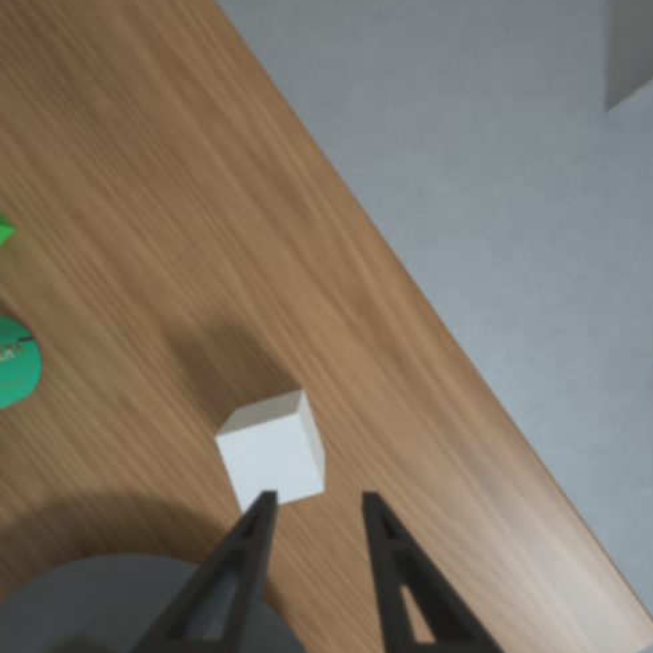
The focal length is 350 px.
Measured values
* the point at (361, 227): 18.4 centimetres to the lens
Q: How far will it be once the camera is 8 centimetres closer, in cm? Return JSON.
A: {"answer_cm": 10.4}
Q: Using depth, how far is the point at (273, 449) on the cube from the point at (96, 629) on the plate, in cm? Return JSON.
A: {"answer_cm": 17.6}
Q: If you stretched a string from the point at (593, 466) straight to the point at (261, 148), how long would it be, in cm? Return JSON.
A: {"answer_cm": 135.6}
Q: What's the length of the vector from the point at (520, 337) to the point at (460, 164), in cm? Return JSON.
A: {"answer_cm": 52.8}
